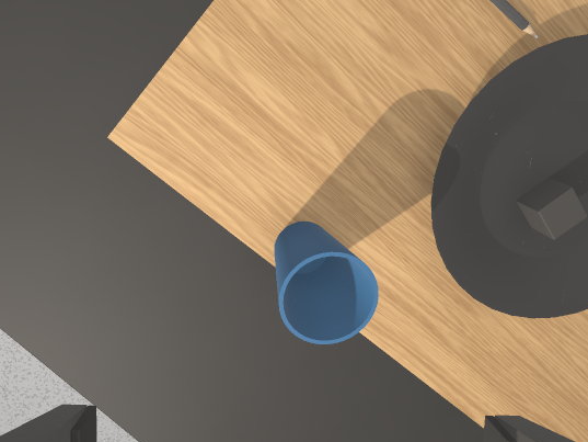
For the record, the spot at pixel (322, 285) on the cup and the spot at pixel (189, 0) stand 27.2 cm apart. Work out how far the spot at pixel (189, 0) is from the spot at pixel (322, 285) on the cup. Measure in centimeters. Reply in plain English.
I get 27.2 centimeters.
